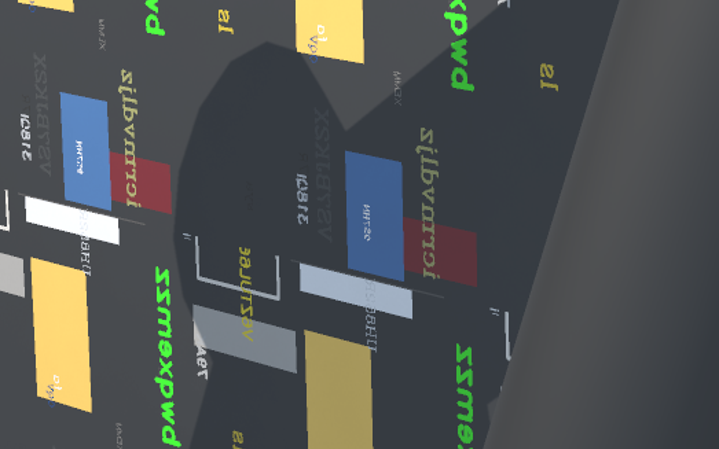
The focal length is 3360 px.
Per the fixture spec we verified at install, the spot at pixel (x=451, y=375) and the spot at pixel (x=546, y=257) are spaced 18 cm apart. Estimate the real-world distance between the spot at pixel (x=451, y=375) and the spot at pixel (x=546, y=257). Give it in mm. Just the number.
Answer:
180
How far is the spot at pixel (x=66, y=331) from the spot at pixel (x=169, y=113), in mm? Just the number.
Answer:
71
